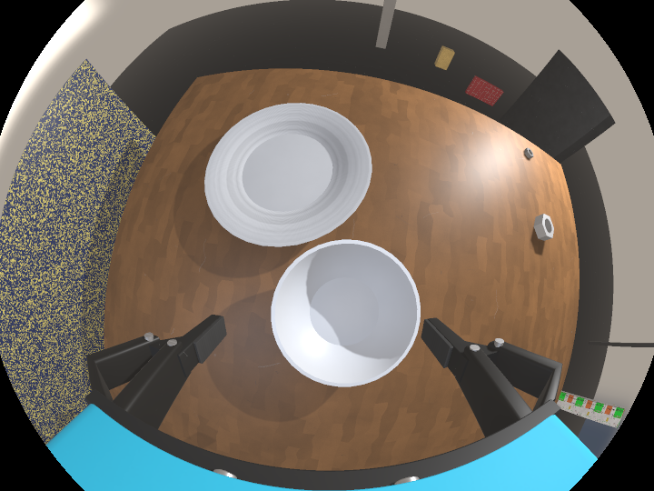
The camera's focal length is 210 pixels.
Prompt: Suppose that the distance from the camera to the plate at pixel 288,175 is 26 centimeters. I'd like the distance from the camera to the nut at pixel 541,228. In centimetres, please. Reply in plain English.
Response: That's 24cm.

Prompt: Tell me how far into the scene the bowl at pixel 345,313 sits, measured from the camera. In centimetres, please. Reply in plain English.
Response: 22.7cm from the camera.

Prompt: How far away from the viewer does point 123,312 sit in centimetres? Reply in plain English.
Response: The depth is 22.2cm.

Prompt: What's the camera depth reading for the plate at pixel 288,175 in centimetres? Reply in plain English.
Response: The camera is 26cm from the plate at pixel 288,175.

